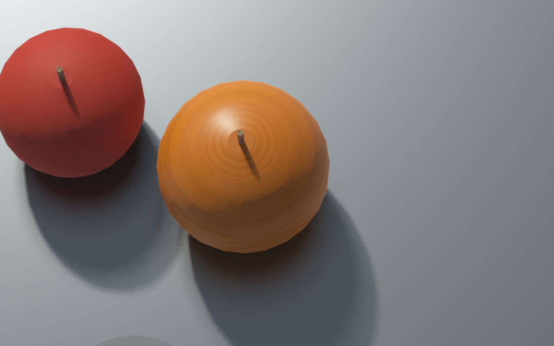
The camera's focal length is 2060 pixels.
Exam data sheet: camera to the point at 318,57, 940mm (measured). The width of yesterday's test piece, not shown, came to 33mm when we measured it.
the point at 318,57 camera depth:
940mm
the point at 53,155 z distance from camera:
880mm
